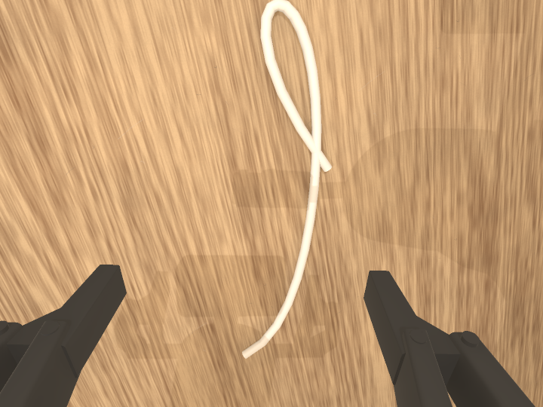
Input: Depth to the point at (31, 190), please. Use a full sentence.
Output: The camera sees the point at (31, 190) at a depth of 206 millimeters.
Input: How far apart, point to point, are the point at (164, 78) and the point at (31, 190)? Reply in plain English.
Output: Straight-line distance, the point at (164, 78) to the point at (31, 190): 114 millimeters.
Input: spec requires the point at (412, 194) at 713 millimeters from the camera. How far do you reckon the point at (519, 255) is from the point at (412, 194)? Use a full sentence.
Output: The vector from the point at (519, 255) to the point at (412, 194) has a length of 125 millimeters.
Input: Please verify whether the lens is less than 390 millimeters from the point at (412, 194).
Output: yes
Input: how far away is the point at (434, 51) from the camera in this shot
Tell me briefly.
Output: The depth of the point at (434, 51) is 212 millimeters.
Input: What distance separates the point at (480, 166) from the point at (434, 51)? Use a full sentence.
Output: As the crow flies, the point at (480, 166) to the point at (434, 51) is 96 millimeters.
